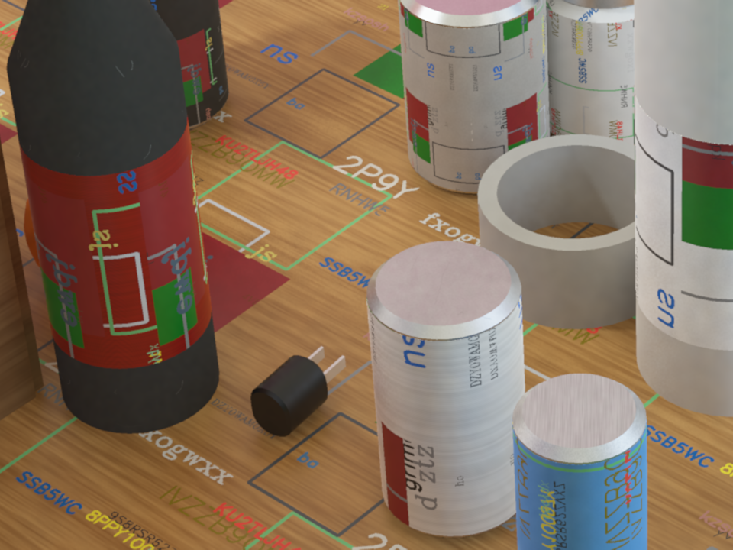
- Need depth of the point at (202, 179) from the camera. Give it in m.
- 1.49 m
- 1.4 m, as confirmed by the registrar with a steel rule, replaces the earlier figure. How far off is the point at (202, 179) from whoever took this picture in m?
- 1.4 m
